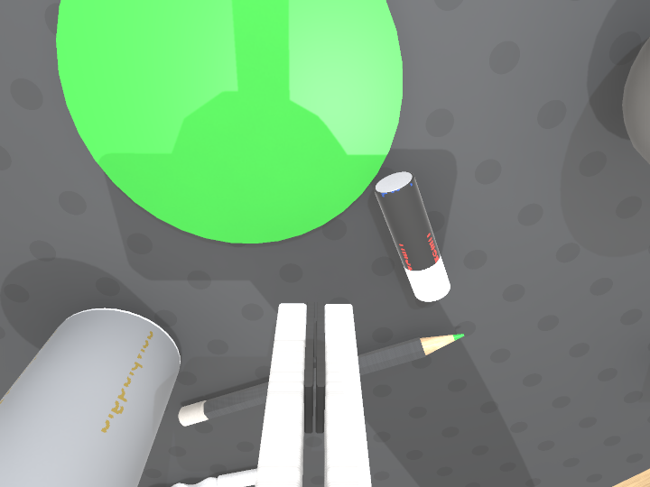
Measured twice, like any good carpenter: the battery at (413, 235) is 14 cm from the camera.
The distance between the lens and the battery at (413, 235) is 14 cm.
